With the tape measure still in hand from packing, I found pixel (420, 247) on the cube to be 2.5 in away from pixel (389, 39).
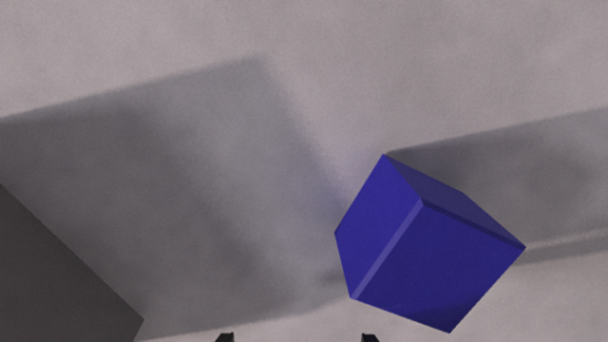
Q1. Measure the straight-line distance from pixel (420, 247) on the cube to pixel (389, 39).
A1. 2.5 in.

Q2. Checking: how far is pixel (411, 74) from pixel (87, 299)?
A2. Approx. 5.6 in.

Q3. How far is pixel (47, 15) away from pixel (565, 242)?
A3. Approx. 8 in.

